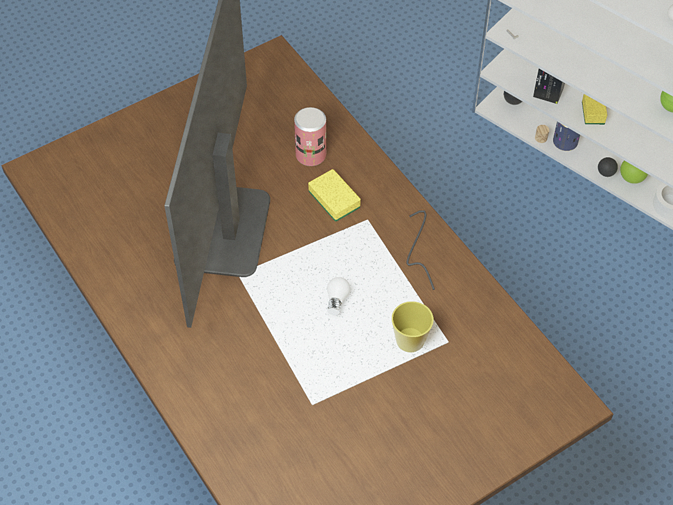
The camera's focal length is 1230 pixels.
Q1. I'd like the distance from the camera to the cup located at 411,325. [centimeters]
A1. about 240 cm

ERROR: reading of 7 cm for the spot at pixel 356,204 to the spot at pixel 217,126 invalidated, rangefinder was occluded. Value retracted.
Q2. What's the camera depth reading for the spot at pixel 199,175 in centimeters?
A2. about 220 cm

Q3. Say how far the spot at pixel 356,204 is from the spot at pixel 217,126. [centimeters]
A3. about 38 cm

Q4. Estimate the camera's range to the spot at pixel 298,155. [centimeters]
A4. about 263 cm

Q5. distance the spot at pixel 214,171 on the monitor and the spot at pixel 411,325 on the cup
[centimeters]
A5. about 48 cm

